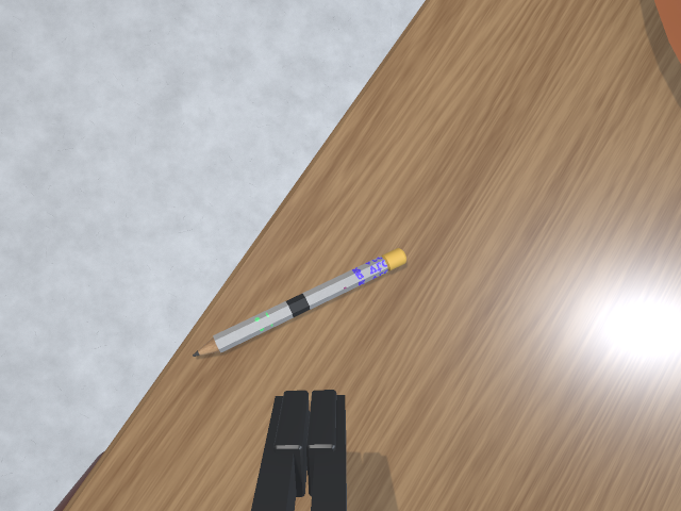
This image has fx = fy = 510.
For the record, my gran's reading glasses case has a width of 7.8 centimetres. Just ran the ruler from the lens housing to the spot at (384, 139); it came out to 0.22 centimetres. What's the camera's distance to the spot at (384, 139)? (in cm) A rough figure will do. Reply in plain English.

About 24 centimetres, going by the photo. Is 0.22 centimetres a typo?

